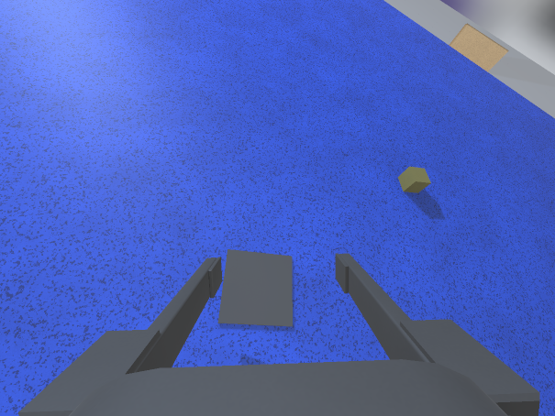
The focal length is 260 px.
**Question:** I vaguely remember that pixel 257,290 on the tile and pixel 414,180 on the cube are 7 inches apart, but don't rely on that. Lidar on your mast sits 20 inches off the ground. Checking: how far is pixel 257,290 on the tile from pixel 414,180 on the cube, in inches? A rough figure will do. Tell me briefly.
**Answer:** My estimate is 8 inches.

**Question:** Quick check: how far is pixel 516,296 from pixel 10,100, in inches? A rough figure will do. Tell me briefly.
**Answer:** Roughly 20 inches in a straight line.

